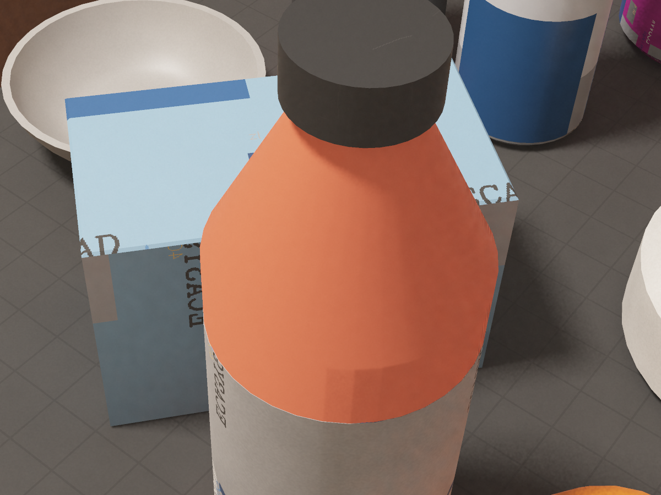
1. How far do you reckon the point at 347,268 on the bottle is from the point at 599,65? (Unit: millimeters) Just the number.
308
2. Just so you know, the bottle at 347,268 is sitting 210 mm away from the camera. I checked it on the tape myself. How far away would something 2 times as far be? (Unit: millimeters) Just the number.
420
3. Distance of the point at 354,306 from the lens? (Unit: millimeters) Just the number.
213
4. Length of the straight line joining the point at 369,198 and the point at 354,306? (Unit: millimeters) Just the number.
21
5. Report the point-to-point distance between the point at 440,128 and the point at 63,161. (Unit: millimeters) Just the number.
163
